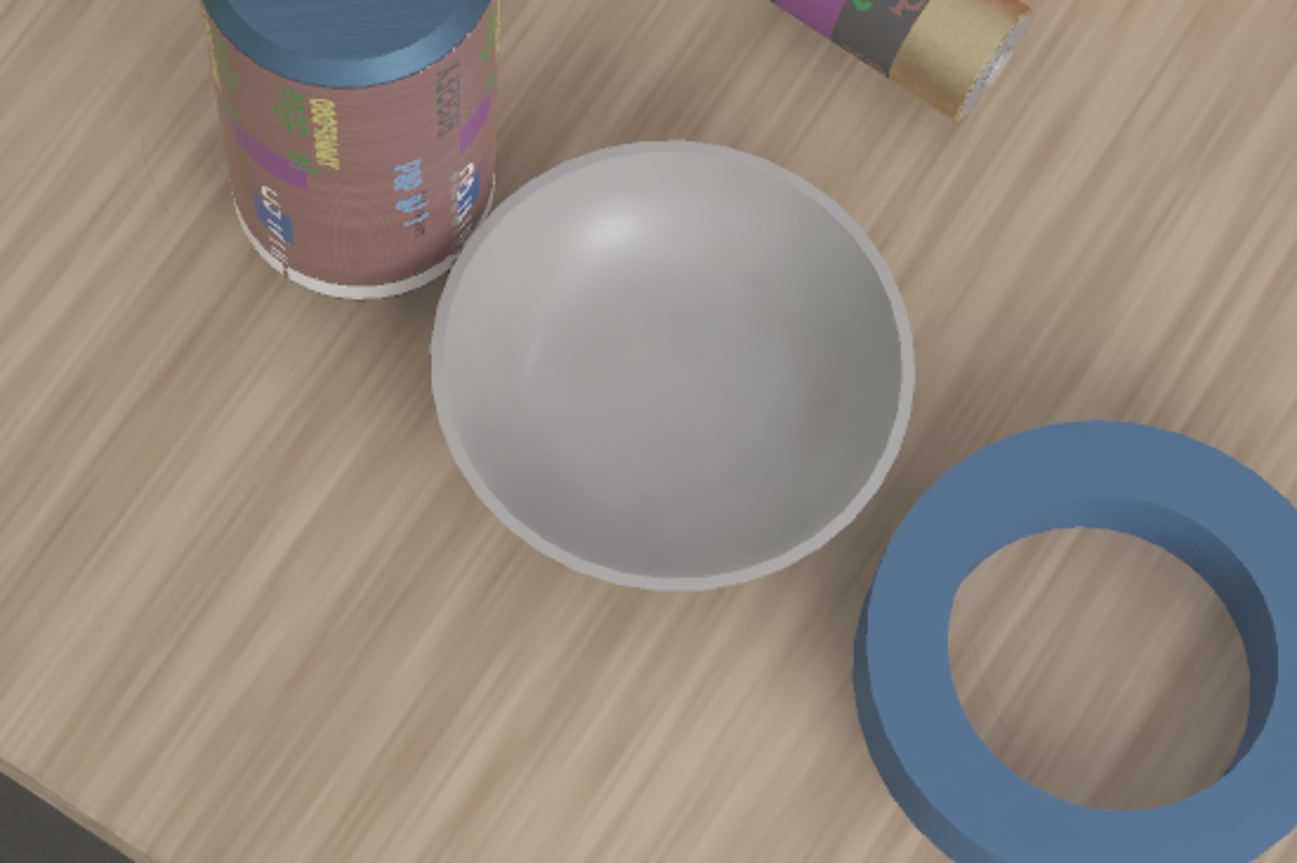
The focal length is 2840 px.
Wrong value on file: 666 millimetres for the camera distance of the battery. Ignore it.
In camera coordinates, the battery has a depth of 697 millimetres.
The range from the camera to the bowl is 699 millimetres.
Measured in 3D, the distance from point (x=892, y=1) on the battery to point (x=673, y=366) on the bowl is 104 millimetres.
